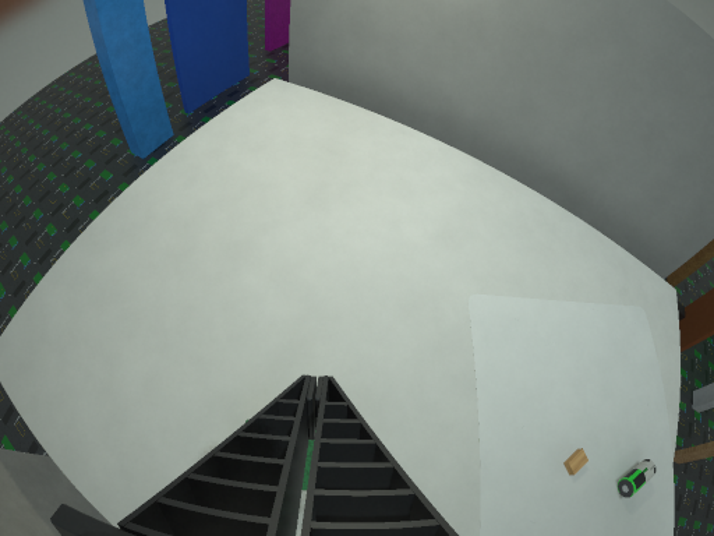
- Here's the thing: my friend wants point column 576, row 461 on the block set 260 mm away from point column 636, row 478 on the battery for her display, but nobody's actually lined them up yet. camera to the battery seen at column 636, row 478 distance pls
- The depth is 284 mm.
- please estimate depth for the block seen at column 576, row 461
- About 316 mm from the camera.
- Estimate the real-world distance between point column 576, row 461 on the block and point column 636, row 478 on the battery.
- That's roughly 115 mm.
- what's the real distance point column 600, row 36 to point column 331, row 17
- My estimate is 506 mm.
